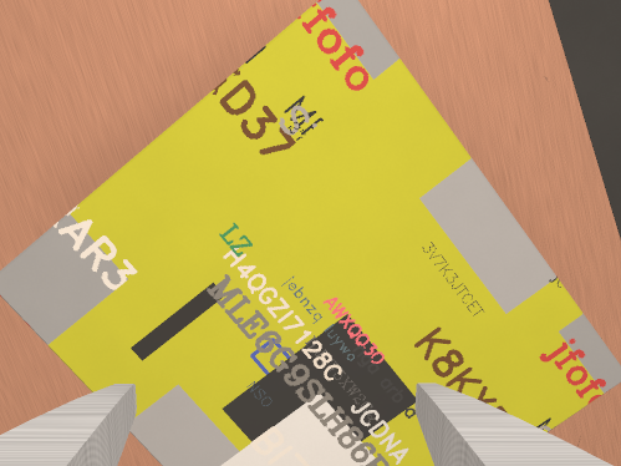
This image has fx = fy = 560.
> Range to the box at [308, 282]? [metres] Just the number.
0.211
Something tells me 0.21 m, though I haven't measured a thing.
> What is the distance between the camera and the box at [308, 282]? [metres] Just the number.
0.211
